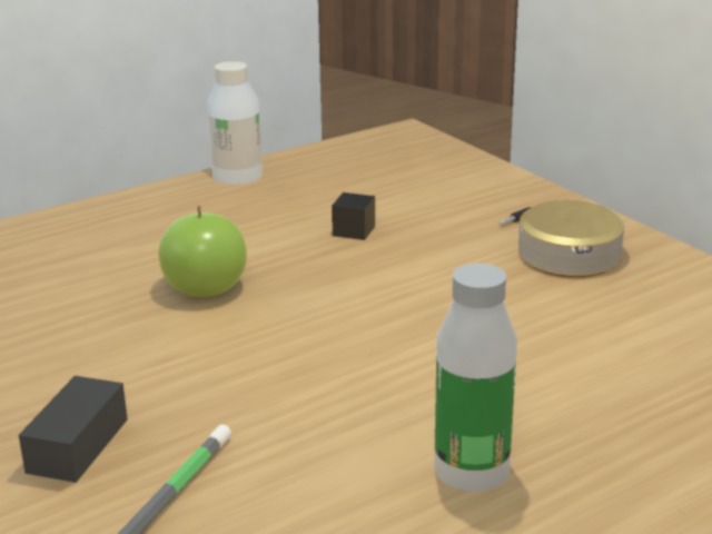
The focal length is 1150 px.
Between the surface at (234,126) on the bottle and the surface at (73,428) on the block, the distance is 45.5 cm.
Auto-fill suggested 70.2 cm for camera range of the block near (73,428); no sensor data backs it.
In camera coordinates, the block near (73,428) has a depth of 70.1 cm.
